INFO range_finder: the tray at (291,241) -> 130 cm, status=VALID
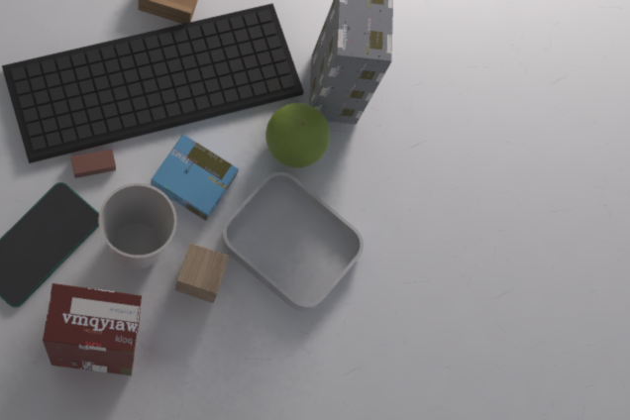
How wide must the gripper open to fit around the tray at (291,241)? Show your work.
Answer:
Distance = 130.0 cm (as stated)
Endpoints: (244, 201), (338, 280)
Apparent size = √((338 - 244)² + (280 - 201)²) = 123 px
Focal length ≈ 1080 px
Real size = distance · apparent size / focal length = 130.0 · 123 / 1080 = 14.8 cm
